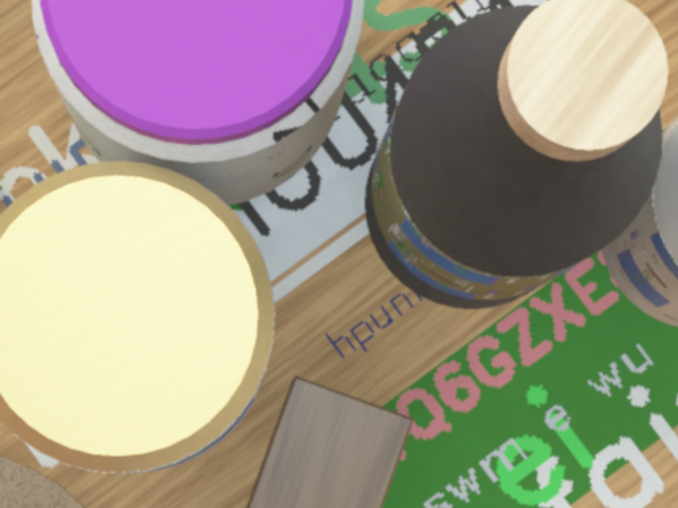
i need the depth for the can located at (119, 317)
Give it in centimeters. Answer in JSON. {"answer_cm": 57.6}
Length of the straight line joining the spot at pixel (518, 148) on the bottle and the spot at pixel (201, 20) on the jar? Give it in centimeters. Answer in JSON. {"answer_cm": 10.6}
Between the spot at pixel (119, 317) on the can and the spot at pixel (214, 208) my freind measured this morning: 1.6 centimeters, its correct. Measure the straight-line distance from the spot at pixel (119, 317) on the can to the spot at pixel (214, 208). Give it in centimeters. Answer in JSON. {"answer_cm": 1.6}
